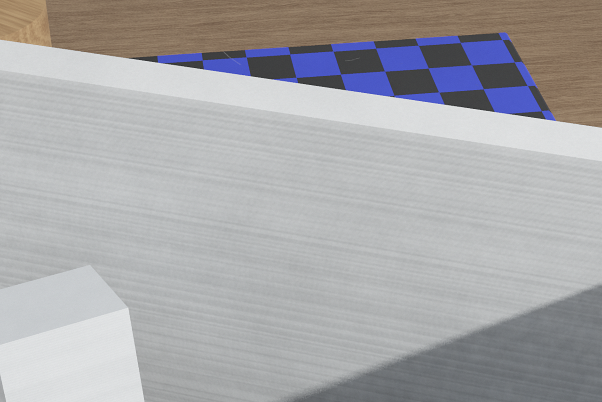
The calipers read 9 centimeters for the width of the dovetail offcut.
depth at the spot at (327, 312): 30.9 centimeters
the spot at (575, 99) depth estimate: 207.4 centimeters
